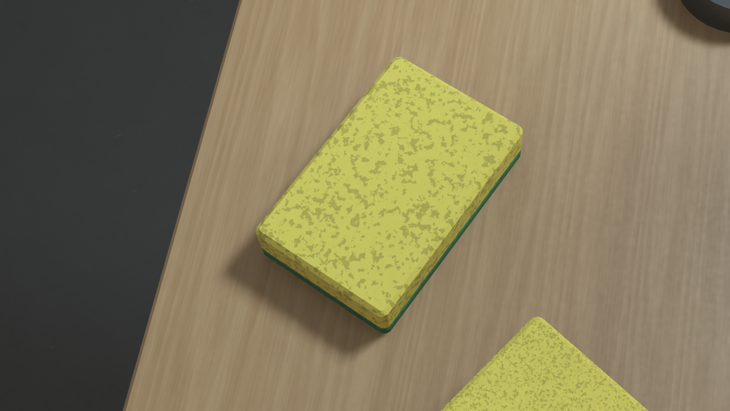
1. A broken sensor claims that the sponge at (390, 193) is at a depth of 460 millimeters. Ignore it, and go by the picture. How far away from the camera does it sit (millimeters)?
538 millimeters
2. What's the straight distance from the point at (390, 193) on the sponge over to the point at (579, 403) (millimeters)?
126 millimeters
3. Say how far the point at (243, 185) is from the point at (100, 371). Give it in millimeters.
936 millimeters
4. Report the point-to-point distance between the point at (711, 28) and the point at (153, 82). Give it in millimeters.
1117 millimeters
